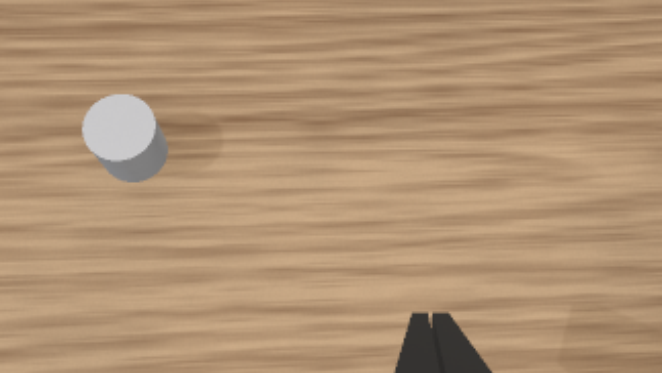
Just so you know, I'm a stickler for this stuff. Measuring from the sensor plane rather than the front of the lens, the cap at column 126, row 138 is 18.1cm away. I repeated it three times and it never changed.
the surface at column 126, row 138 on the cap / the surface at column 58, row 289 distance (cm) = 4.3
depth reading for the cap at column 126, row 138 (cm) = 18.1
